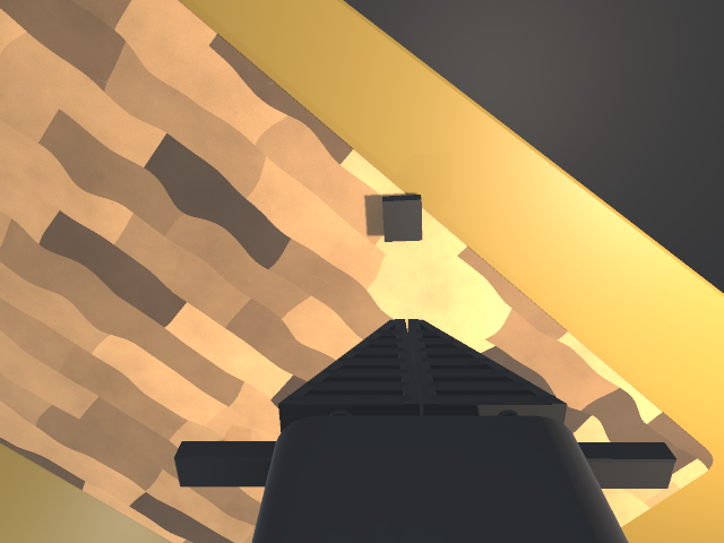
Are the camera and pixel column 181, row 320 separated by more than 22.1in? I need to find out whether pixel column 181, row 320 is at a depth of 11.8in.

No.

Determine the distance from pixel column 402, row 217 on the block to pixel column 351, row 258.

I'd say 2in.

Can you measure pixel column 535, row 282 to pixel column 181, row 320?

Looks like 10.4in.

